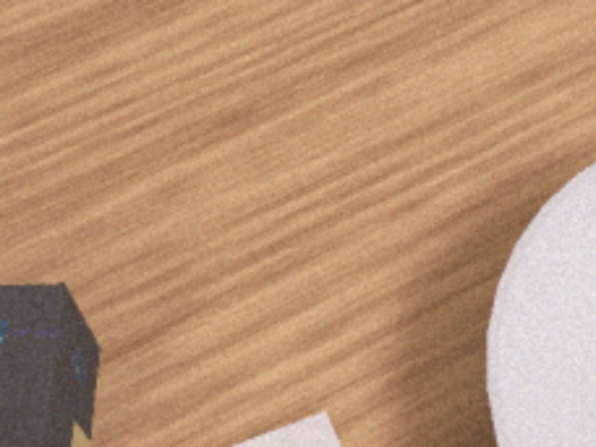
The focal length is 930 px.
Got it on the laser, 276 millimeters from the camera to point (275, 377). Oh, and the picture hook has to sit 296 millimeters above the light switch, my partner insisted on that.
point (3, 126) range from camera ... 337 millimeters
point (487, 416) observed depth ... 265 millimeters
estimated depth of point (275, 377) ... 276 millimeters
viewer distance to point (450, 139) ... 322 millimeters
